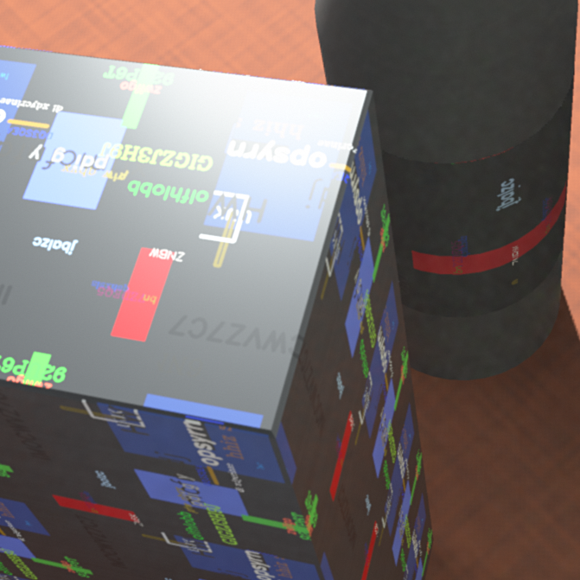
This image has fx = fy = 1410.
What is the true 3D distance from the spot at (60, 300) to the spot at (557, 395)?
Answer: 24 centimeters
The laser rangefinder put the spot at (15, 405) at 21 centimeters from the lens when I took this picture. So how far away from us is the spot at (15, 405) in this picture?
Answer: 21 centimeters
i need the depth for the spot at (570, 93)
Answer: 33.5 centimeters
